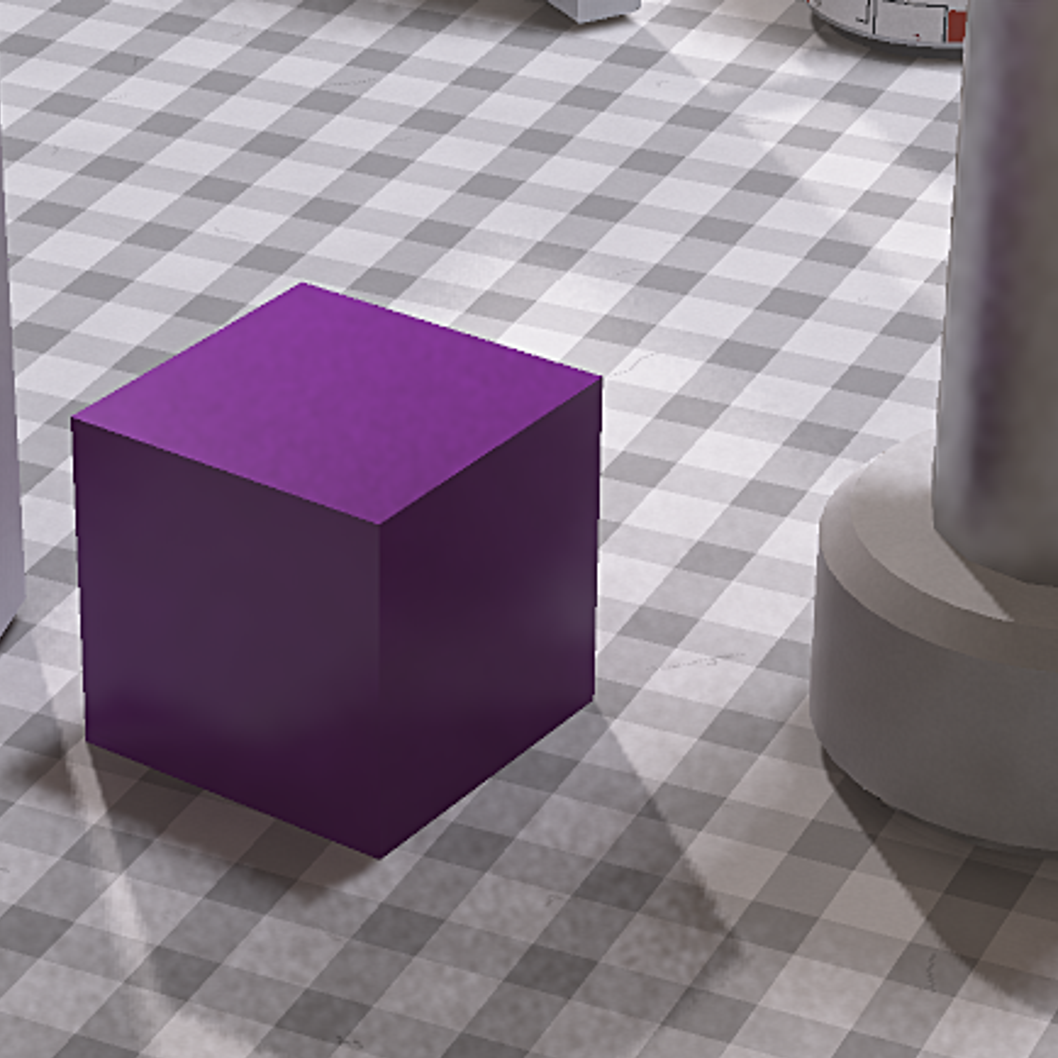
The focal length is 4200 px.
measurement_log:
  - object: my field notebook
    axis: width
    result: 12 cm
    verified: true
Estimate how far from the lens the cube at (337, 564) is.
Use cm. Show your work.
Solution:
Actual size ≈ 7.2 cm
Edges: (80, 564), (596, 578)
Apparent size = √((596 - 80)² + (578 - 564)²) = 516 px
Distance from the camera = focal length · actual size / apparent size = 4200 · 7.2 / 516 = 58.6 cm
